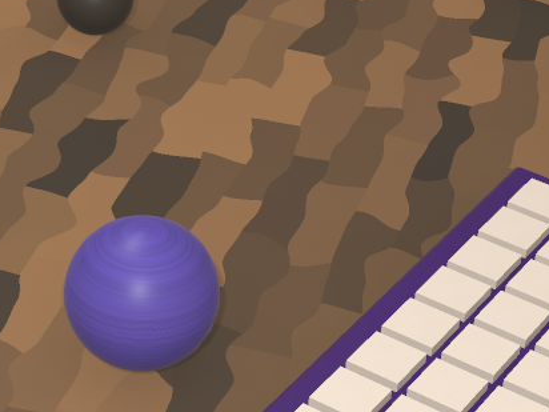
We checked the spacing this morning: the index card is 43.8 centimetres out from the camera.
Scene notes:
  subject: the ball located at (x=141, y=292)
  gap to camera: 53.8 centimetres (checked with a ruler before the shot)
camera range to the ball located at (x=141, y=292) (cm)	53.8
